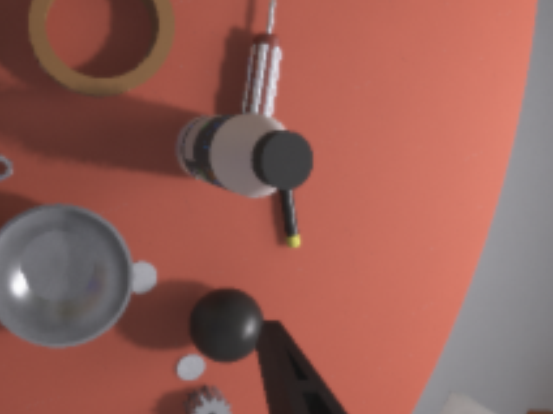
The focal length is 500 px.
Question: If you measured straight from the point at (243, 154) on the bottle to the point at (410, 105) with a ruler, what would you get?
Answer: It comes to 24.1 cm.

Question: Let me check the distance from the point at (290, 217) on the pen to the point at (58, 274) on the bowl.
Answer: ~18.2 cm

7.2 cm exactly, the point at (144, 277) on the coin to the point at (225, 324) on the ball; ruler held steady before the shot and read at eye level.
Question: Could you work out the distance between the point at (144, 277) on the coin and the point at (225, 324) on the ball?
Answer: It comes to 7.2 cm.

